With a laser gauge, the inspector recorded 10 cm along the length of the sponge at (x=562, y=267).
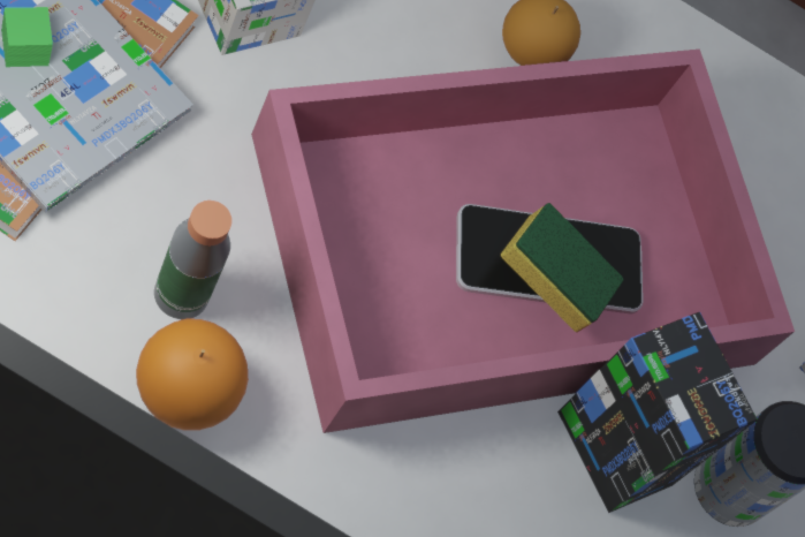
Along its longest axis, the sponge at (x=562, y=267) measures 10 cm.
